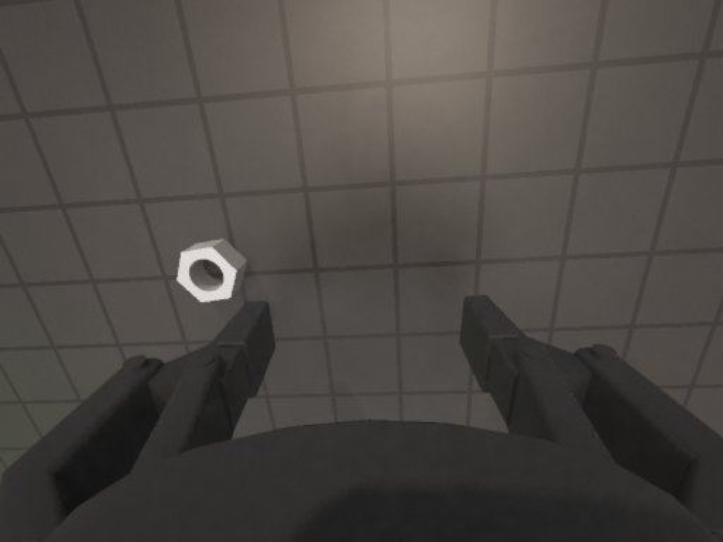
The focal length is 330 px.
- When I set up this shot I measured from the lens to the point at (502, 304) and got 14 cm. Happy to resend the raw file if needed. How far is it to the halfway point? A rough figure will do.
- 7 cm
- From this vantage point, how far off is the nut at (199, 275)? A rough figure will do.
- 14 cm
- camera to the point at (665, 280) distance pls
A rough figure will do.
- 13 cm
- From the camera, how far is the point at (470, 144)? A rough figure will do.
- 12 cm
